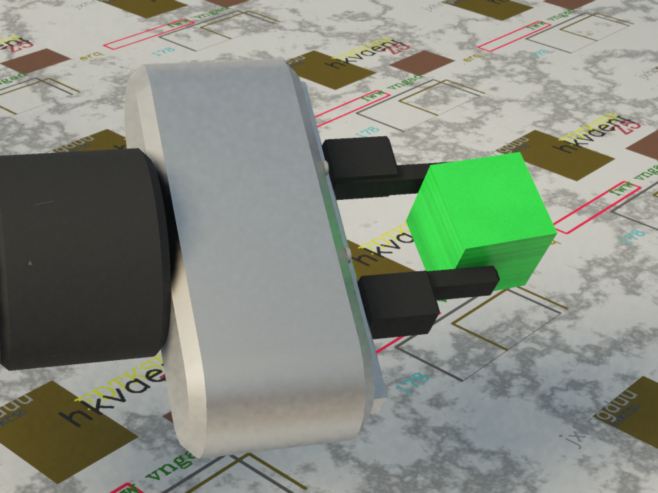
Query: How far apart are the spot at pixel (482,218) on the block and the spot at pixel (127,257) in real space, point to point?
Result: 0.12 m
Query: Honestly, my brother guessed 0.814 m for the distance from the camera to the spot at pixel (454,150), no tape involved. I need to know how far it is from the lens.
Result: 0.847 m
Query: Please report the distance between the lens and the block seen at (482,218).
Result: 0.443 m
